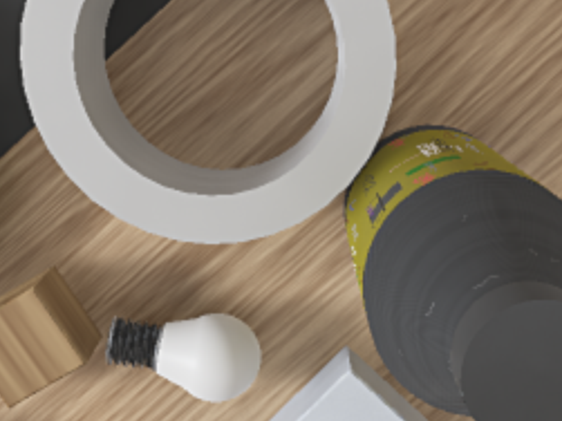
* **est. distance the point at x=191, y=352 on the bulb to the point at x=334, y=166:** 8.1 centimeters.
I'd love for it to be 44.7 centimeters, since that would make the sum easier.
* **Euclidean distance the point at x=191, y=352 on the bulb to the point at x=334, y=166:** 8.1 centimeters.
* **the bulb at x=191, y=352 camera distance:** 33.1 centimeters.
